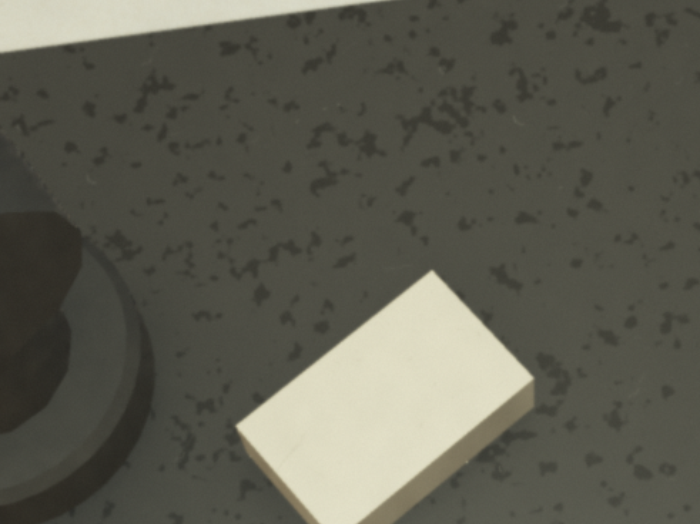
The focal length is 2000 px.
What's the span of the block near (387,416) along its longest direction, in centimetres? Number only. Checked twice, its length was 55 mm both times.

5.5

